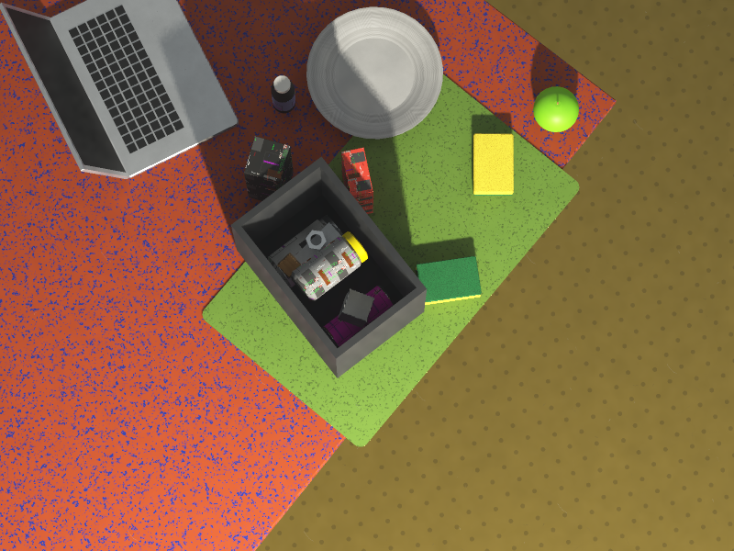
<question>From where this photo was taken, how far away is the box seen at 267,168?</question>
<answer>4.62 m</answer>
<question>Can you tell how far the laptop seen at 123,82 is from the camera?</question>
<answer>4.85 m</answer>
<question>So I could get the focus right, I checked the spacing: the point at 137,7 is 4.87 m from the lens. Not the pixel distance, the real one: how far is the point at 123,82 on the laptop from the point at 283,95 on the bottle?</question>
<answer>0.32 m</answer>
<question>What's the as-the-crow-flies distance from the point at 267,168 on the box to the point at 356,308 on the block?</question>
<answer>0.29 m</answer>
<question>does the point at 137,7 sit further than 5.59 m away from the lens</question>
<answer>no</answer>
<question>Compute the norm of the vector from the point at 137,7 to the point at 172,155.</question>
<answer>0.29 m</answer>
